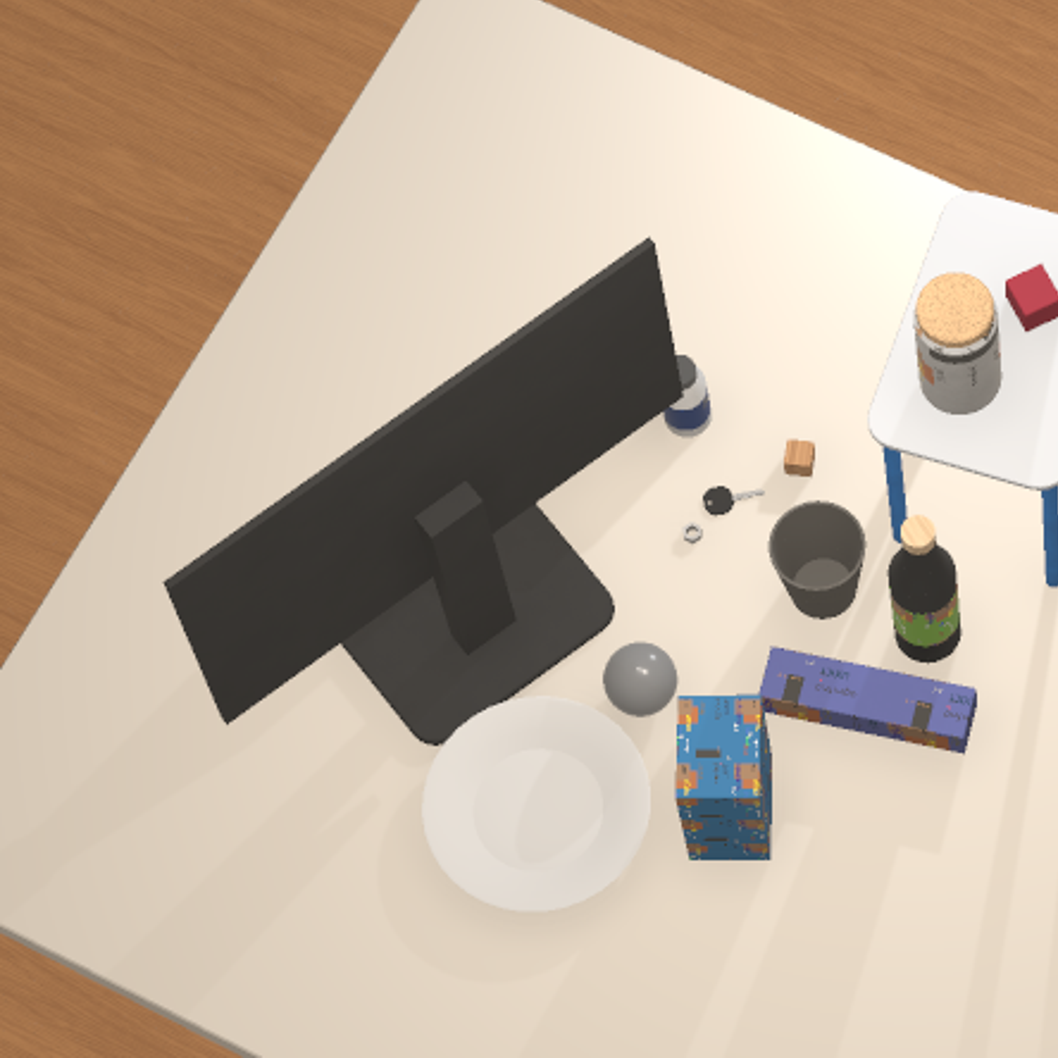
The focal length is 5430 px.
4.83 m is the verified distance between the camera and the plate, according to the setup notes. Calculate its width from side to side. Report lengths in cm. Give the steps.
Depth = 483.0 cm (your figure)
Opposite edges: (422, 804), (649, 804)
Size in the image = 649 - 422 = 227 px
Real size = depth * size in the image / focal length = 483.0 * 227 / 5430 = 20.2 cm
